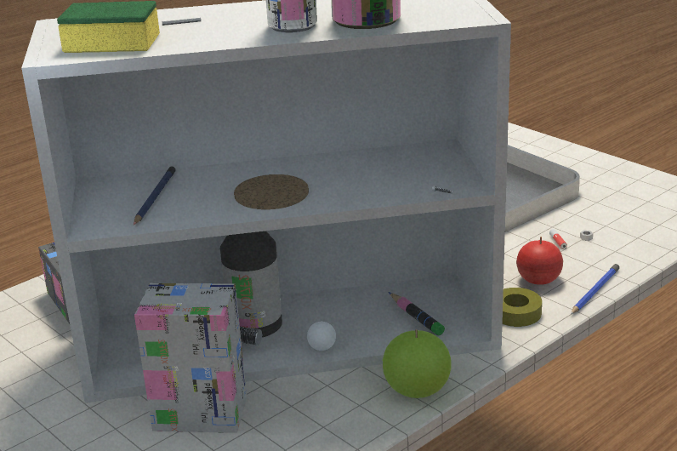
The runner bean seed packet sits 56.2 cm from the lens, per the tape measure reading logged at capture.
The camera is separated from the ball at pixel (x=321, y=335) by 128.6 cm.
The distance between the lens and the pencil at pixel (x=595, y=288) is 141.6 cm.
